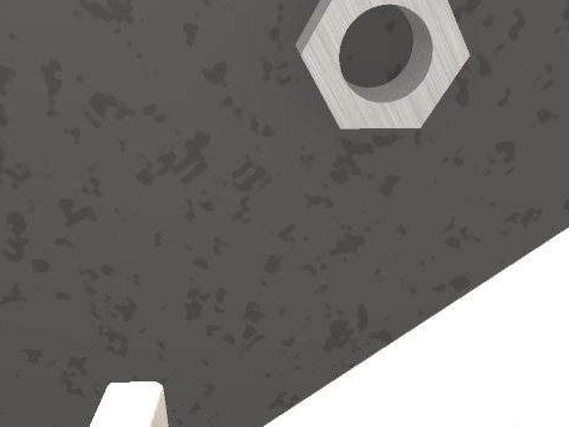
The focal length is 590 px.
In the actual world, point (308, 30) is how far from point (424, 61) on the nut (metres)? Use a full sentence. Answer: Going straight from point (424, 61) on the nut to point (308, 30) covers 0.027 metres.
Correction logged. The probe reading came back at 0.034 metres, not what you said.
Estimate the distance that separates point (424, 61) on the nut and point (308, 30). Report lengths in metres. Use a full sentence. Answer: The Euclidean distance from point (424, 61) on the nut to point (308, 30) measures 0.034 metres.
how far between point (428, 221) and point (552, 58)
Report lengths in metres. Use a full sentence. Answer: Taking depth into account, point (428, 221) and point (552, 58) are 0.064 metres apart.
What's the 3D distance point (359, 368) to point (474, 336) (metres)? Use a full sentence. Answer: The Euclidean distance from point (359, 368) to point (474, 336) measures 0.324 metres.
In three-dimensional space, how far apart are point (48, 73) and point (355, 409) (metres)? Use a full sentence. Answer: A straight line from point (48, 73) to point (355, 409) would be 1.61 metres long.
